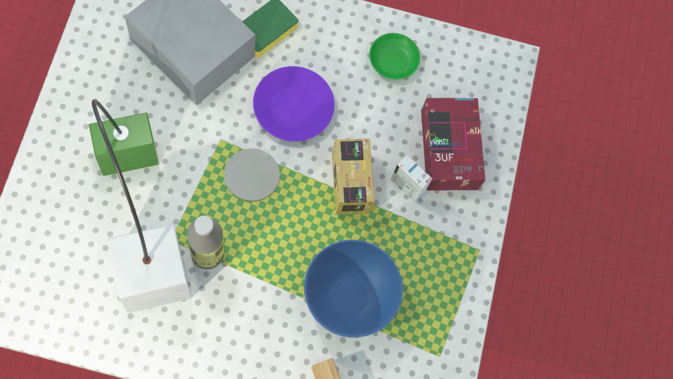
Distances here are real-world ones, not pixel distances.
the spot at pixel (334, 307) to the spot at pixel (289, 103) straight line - 0.4 metres
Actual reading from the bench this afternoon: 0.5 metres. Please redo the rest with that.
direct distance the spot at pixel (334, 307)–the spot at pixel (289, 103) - 0.5 metres
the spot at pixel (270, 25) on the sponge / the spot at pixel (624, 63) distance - 1.7 metres
